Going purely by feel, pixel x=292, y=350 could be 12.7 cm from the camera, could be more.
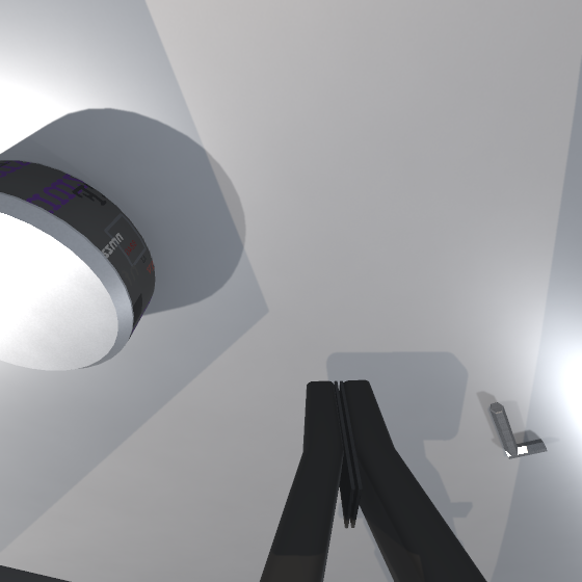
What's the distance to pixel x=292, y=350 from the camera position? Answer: 19.2 cm
